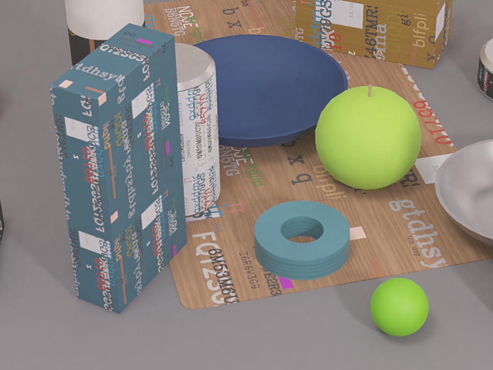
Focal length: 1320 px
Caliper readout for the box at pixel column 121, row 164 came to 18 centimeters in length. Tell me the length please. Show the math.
Real size ≈ 18.0 cm (your figure)
Answer: 18.0 cm
